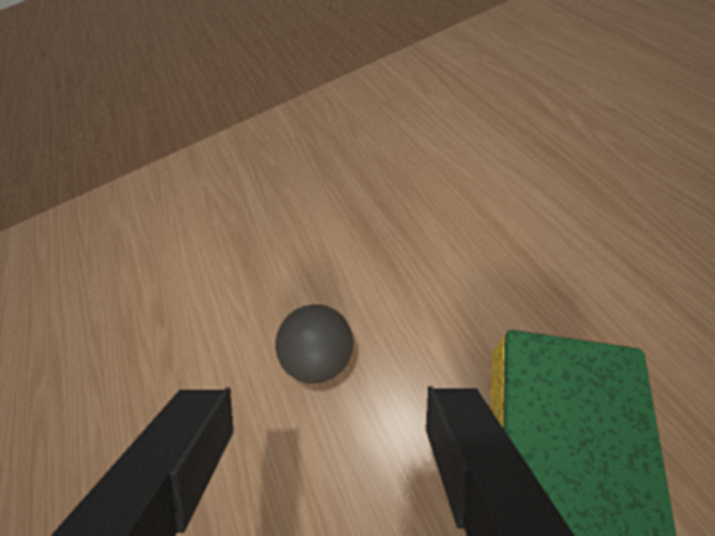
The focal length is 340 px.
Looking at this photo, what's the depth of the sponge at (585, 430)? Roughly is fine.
5 inches.
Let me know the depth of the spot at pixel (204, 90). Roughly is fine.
71 inches.
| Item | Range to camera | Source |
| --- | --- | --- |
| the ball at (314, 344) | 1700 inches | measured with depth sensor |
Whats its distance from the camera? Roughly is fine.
Roughly 7 inches. The 1700 inches figure must have the wrong number or unit.
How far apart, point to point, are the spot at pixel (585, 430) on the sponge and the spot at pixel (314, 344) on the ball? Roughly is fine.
5 inches.
